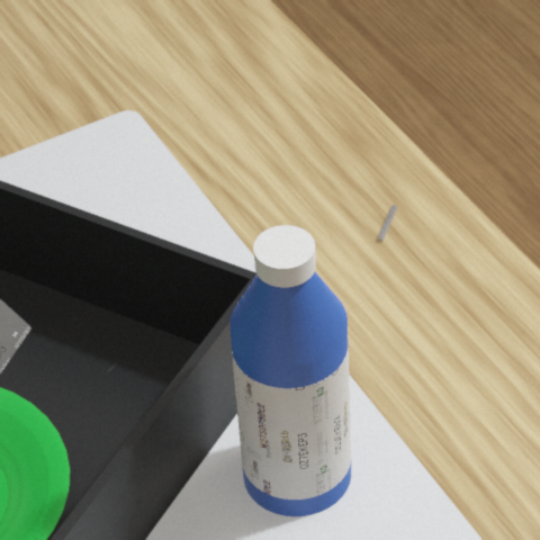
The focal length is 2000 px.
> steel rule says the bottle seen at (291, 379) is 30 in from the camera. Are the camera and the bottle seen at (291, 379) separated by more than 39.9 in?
no
